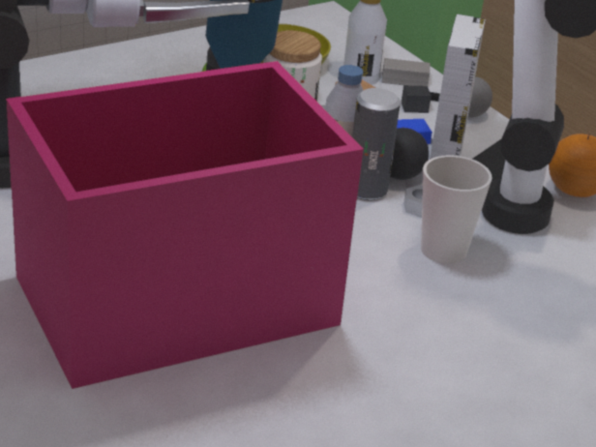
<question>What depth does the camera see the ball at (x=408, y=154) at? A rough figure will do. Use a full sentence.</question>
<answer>The ball at (x=408, y=154) is at a depth of 160 centimeters.</answer>
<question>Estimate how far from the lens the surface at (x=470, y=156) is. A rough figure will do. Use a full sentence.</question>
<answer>The z-distance from the camera to the surface at (x=470, y=156) is 171 centimeters.</answer>
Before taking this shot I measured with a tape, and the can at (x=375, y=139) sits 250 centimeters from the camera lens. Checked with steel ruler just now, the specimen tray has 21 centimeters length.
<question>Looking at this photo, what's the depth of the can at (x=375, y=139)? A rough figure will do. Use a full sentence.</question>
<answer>The can at (x=375, y=139) has a depth from the camera of 250 centimeters.</answer>
